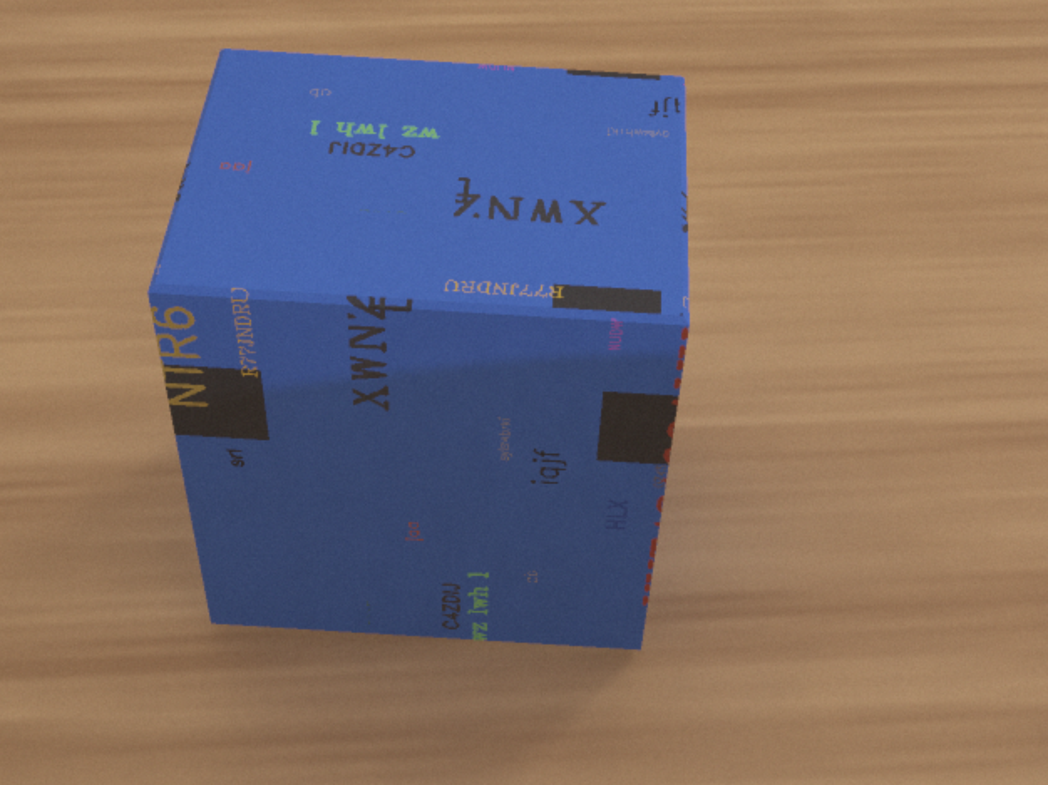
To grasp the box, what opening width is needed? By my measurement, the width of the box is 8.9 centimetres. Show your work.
Physical size = 8.9 cm (your figure)
There's nothing to calculate: the width is 8.9 cm.
